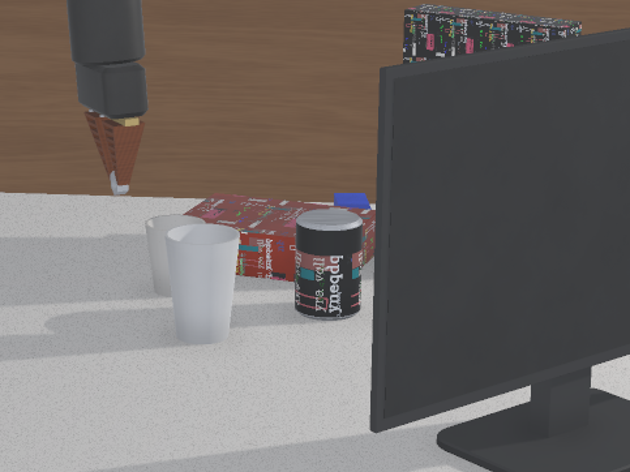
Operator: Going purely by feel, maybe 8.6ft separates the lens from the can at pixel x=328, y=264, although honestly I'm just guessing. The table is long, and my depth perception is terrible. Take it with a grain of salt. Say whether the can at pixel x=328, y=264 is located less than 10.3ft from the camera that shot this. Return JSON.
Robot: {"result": true}
